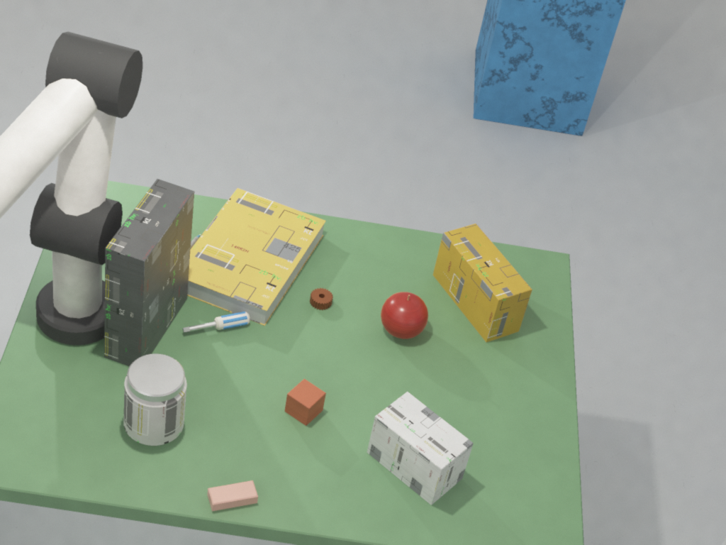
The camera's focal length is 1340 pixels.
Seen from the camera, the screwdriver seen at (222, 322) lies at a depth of 2.02 metres.
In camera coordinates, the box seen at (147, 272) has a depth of 1.83 metres.
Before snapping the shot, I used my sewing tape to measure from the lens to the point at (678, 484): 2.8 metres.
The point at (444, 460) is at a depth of 1.81 metres.
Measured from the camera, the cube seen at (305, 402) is 1.9 metres away.
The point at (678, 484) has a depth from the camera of 2.8 metres.
